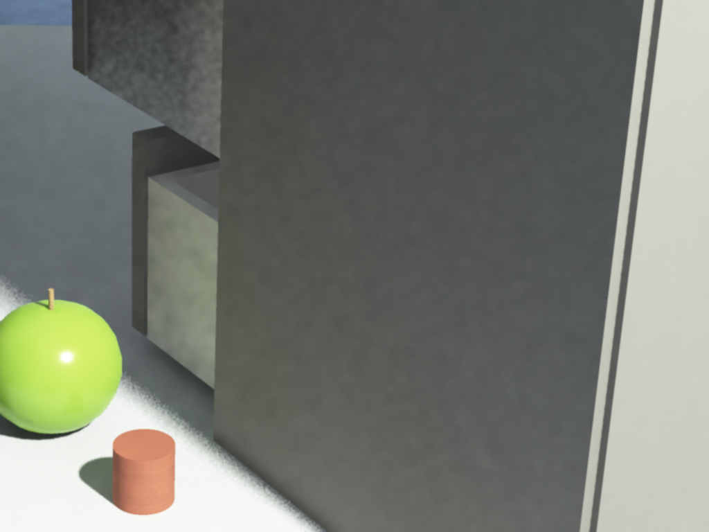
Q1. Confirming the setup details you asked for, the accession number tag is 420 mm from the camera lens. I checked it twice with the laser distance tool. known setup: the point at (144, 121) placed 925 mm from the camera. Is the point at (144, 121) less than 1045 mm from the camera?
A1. Yes

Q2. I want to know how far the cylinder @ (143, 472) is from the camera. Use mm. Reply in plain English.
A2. 605 mm.

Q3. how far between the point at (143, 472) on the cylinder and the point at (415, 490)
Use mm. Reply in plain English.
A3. Straight line: 94 mm.

